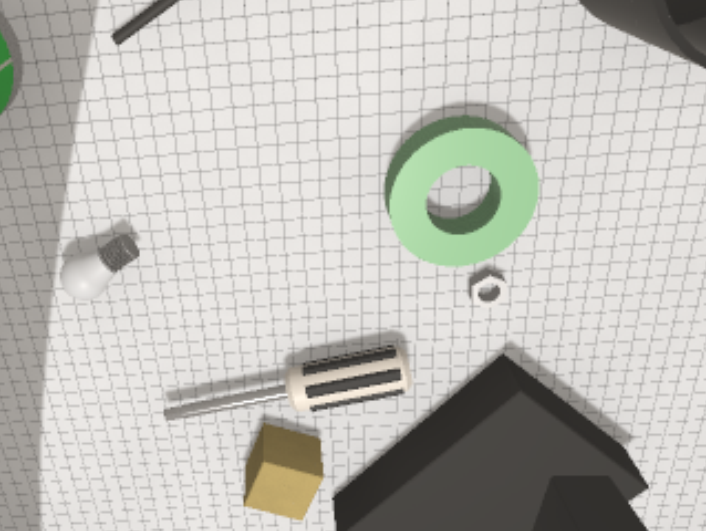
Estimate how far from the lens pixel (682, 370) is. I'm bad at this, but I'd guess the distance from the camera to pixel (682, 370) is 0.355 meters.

0.421 meters.

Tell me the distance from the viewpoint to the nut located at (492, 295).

0.384 meters.

